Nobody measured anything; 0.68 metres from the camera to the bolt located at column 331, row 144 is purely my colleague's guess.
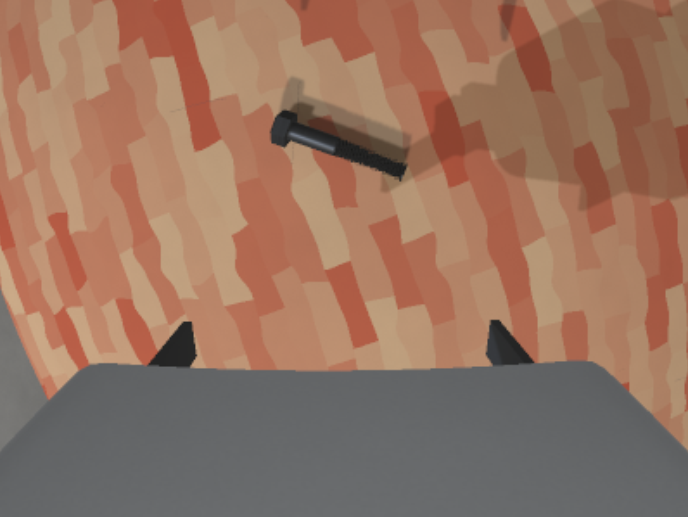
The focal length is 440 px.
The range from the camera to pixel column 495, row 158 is 0.208 metres.
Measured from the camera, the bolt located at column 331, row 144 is 0.202 metres away.
